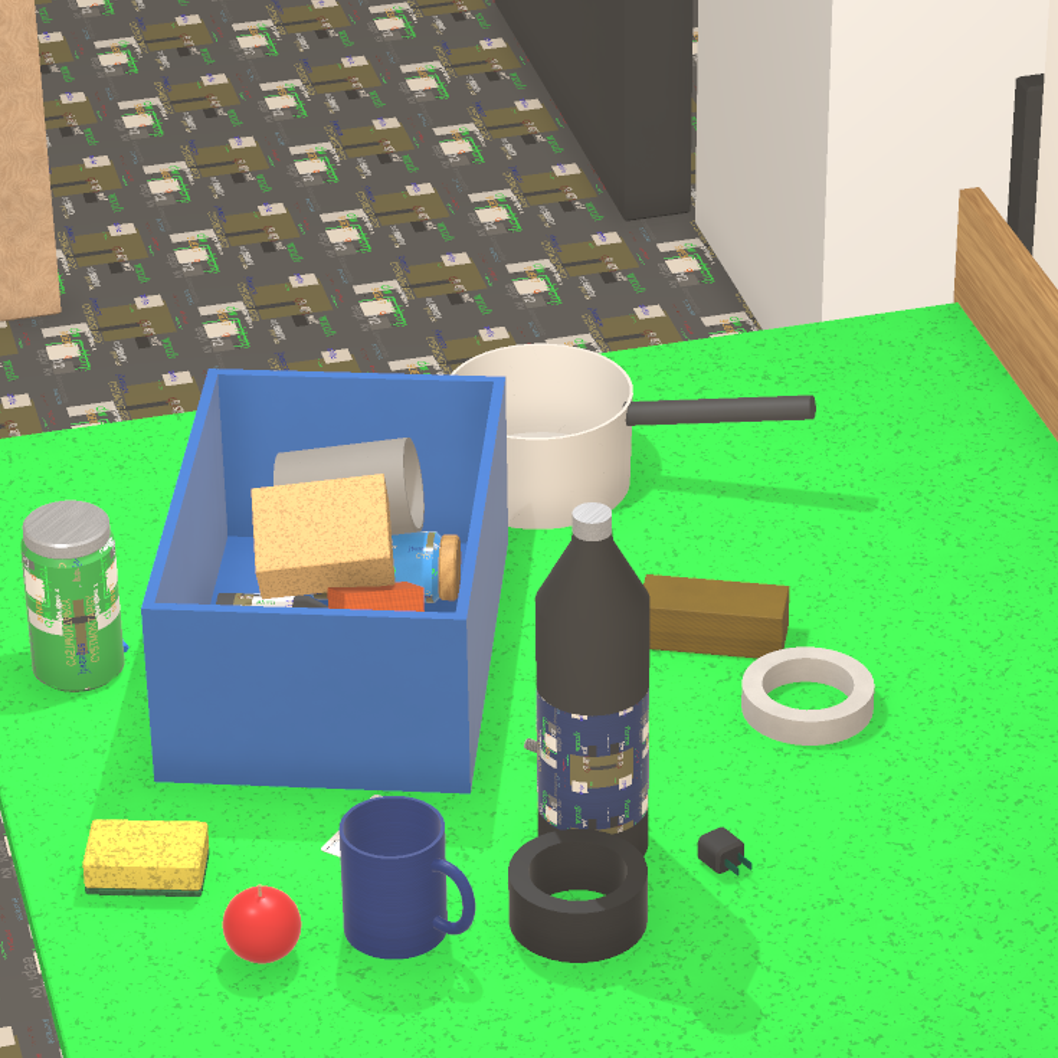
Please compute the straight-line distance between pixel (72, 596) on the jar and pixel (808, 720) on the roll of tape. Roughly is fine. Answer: 62 cm
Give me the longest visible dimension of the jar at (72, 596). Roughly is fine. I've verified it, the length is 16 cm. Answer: 16 cm
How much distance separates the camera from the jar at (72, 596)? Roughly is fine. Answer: 331 cm
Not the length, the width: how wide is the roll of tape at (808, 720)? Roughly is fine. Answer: 11 cm
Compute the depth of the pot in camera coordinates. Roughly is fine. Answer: 366 cm
